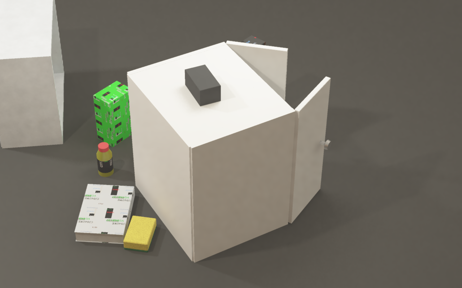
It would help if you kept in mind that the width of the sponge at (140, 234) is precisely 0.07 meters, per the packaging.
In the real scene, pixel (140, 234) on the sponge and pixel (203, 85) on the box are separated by 0.44 meters, point to point.
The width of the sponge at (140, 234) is 0.07 meters.
